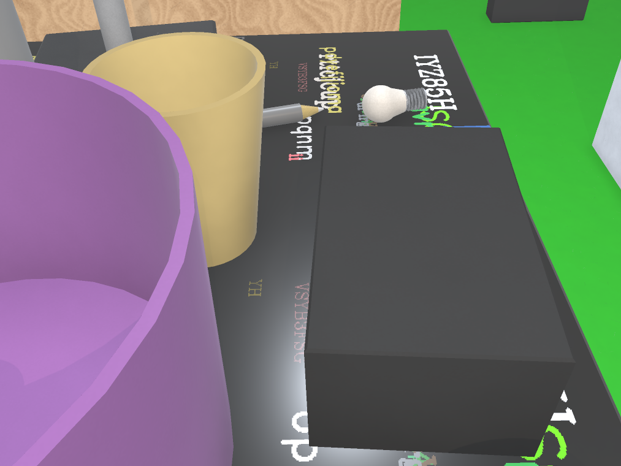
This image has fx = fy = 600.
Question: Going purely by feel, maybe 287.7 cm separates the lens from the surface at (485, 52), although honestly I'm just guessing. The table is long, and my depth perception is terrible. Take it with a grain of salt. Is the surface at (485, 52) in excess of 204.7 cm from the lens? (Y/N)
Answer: Y

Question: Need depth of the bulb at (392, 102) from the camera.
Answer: 31.6 cm

